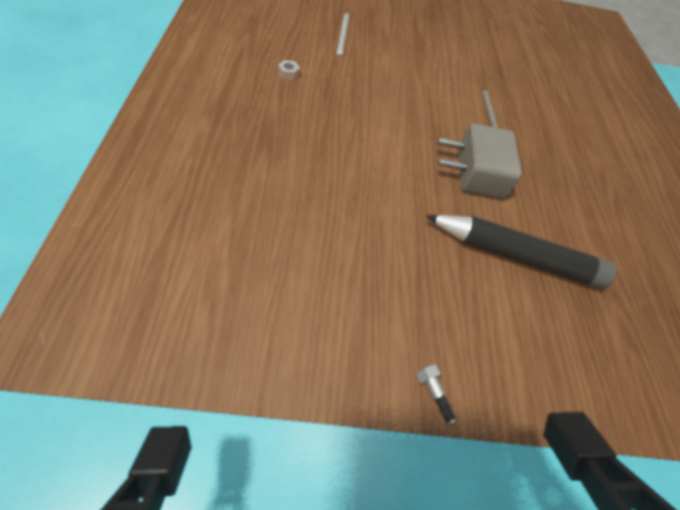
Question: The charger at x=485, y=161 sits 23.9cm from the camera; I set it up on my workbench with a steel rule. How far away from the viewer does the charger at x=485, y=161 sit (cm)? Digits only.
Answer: 23.9

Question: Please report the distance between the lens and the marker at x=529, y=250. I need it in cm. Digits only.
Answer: 22

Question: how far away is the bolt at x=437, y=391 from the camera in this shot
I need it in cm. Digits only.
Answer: 17.7

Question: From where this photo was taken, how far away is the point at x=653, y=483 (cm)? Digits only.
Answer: 17.9

